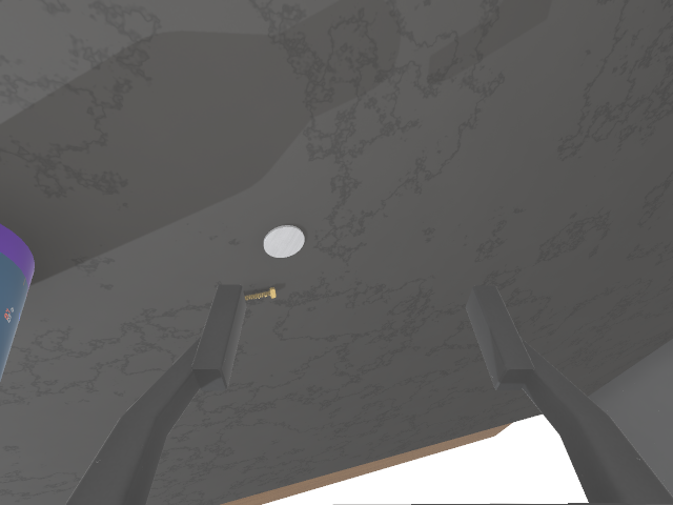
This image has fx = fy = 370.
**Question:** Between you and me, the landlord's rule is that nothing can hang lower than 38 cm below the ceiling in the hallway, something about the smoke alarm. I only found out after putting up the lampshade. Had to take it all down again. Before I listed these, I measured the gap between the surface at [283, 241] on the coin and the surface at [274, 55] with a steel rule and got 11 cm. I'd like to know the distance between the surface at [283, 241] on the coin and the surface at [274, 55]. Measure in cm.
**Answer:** 11 cm

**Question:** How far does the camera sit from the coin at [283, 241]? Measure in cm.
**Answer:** 23.9 cm

